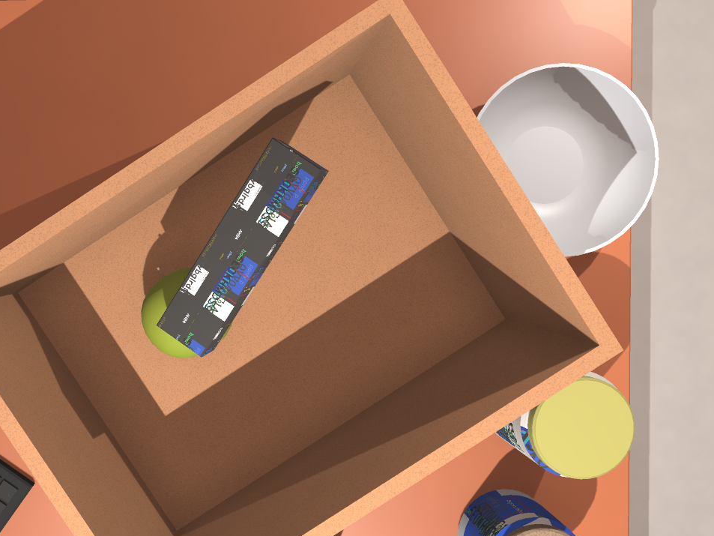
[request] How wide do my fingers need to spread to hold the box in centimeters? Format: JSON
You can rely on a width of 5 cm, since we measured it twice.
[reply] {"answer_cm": 5}
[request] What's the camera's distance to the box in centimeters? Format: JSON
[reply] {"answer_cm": 69.2}
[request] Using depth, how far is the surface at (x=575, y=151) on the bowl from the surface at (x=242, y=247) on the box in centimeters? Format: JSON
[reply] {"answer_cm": 35.5}
